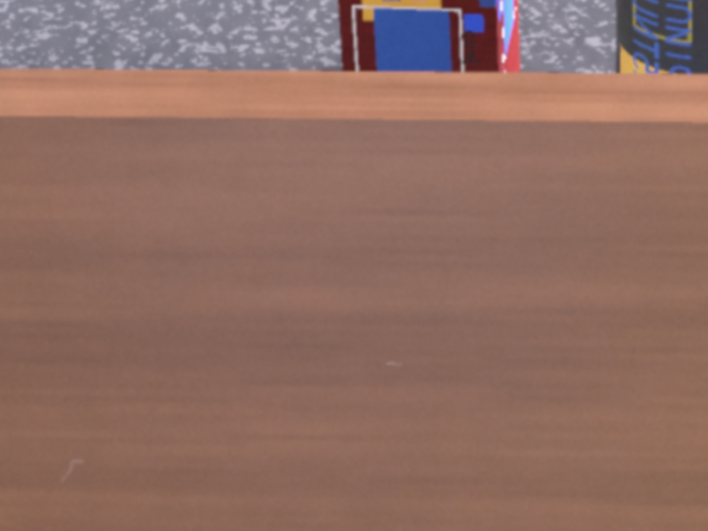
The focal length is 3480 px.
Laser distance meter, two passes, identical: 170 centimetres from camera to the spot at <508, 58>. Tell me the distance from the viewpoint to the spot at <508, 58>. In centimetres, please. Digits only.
170
